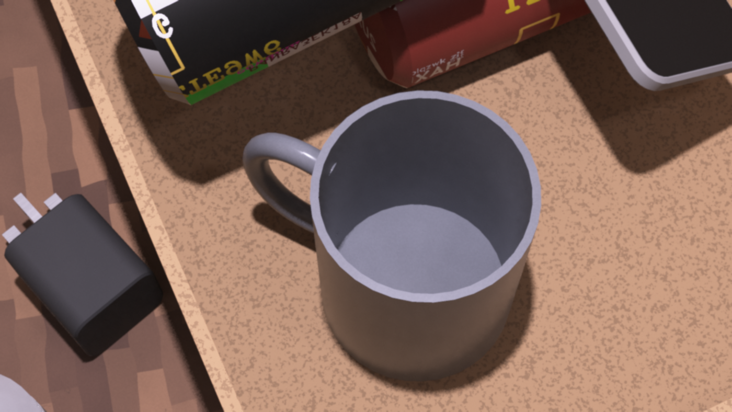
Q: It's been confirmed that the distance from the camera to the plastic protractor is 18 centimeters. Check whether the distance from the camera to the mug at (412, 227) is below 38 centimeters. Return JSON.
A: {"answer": false}
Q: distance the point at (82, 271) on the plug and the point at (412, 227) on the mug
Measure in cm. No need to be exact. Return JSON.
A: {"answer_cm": 14}
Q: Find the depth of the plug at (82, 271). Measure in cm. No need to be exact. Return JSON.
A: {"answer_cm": 48}
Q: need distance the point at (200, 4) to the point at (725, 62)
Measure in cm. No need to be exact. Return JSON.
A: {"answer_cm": 20}
